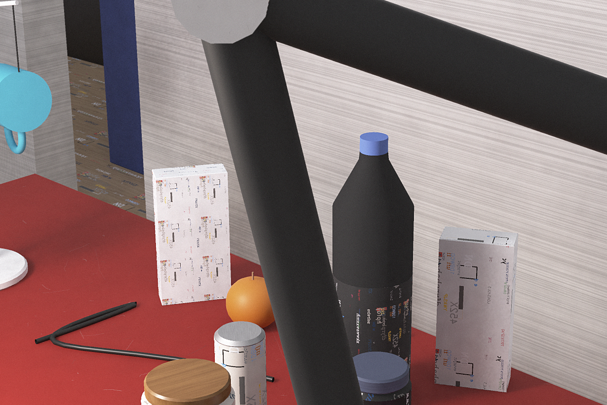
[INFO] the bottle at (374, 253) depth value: 139.9 cm
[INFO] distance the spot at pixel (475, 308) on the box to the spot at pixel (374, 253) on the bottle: 16 cm
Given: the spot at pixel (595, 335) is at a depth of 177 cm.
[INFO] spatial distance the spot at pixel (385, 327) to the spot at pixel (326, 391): 44.4 cm
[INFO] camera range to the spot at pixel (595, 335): 177 cm
